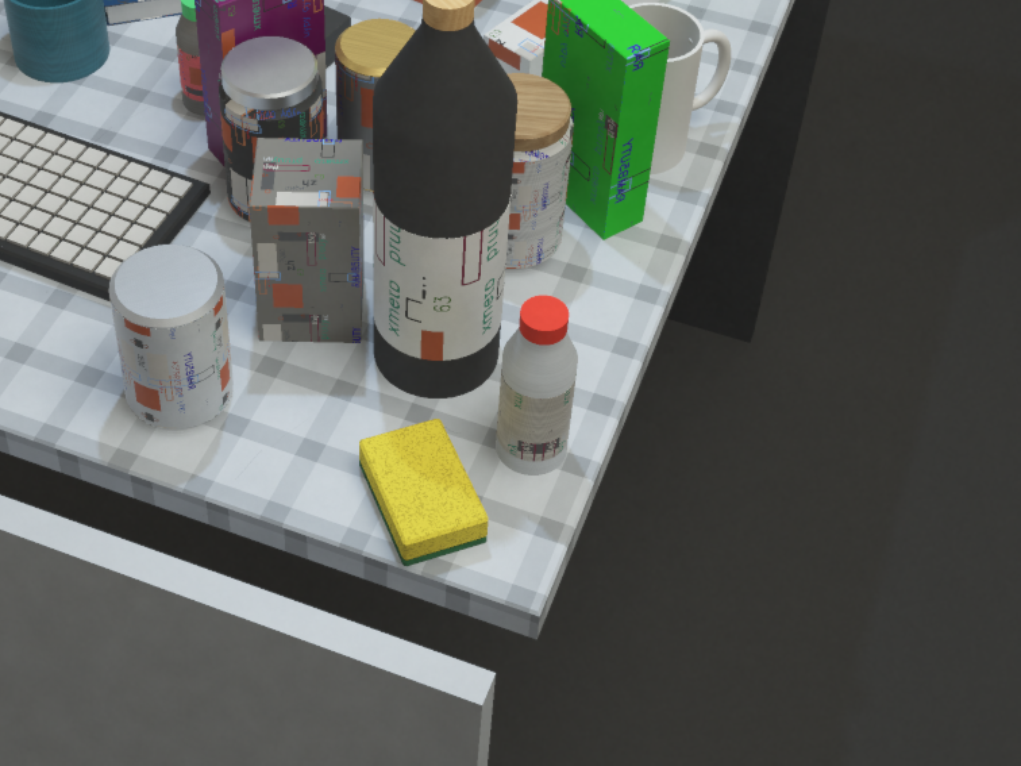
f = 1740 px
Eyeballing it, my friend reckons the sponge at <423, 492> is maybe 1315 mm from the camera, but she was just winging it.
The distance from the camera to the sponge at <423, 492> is 1106 mm.
